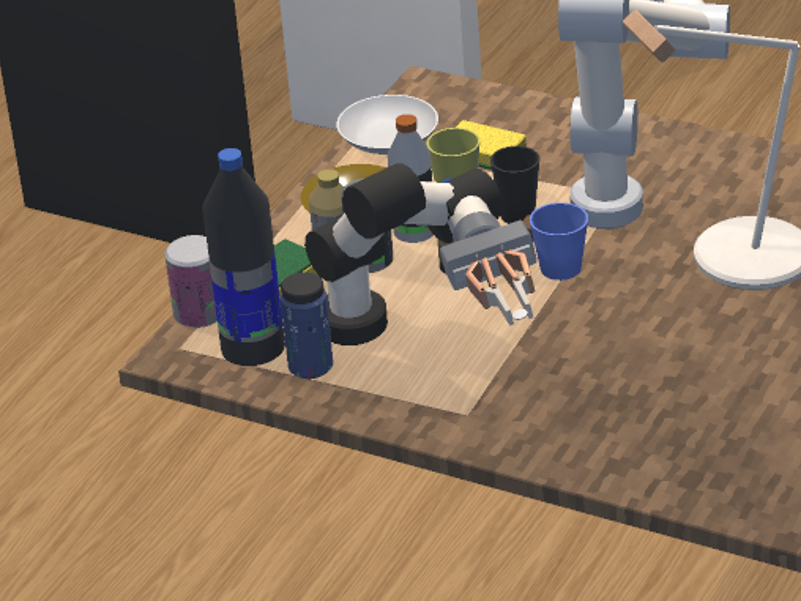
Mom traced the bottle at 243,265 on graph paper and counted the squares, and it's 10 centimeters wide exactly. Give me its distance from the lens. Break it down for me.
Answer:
True size = 10.0 cm (your figure)
Endpoints: (210, 261), (273, 253)
Size in the image = √((273 − 210)² + (261 − 253)²) = 64 px
Focal length ≈ 2630 px
Distance from the camera = focal length × true size ÷ size in the image = 2630 × 10.0 ÷ 64 = 410.9 cm
